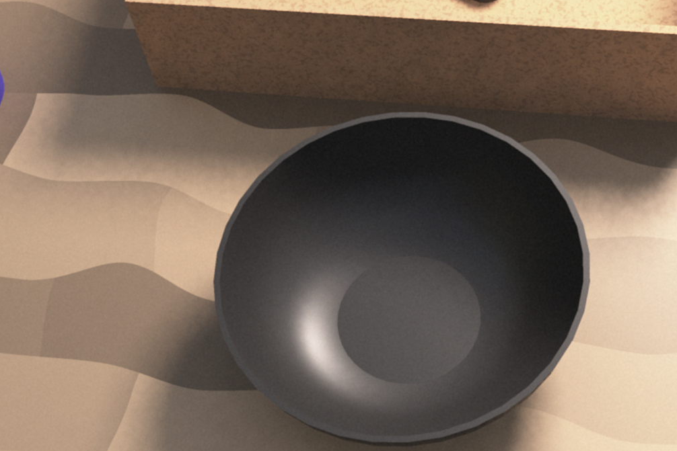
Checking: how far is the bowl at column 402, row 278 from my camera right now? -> 795mm
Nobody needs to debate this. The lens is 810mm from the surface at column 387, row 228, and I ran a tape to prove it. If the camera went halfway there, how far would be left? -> 405mm
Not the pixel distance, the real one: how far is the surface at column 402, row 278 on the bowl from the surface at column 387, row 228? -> 29mm
